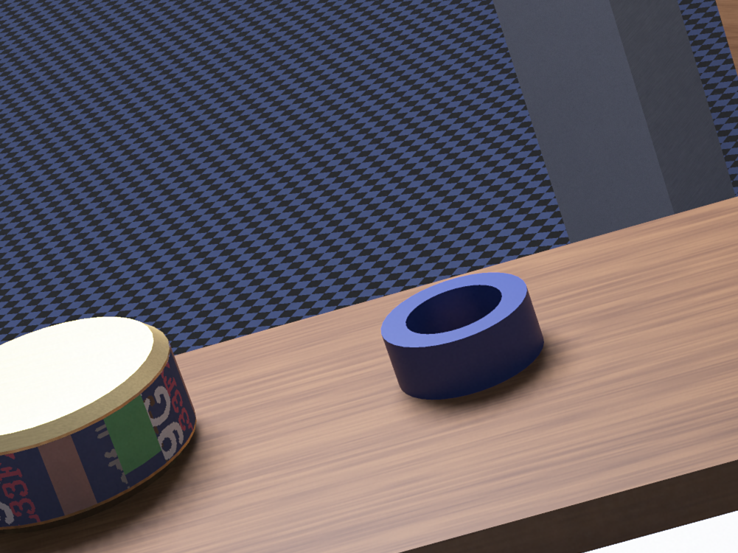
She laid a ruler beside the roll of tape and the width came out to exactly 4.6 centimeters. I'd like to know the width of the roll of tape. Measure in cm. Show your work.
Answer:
Actual span ≈ 4.6 cm (your figure)
So the width is 4.6 cm.
